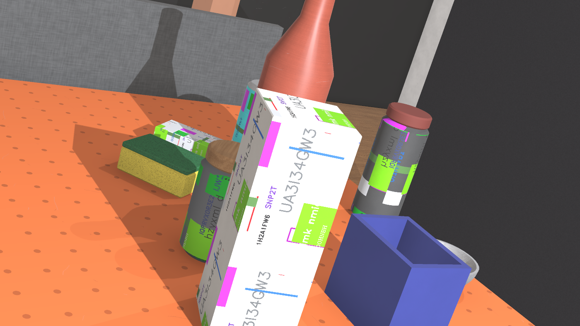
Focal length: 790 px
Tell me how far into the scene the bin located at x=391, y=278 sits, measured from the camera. 69.8 centimetres
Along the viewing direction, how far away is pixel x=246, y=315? 63.7 centimetres
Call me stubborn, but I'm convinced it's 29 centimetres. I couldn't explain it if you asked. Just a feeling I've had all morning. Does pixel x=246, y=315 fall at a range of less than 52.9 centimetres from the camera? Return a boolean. False
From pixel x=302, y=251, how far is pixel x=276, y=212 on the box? 4.3 centimetres
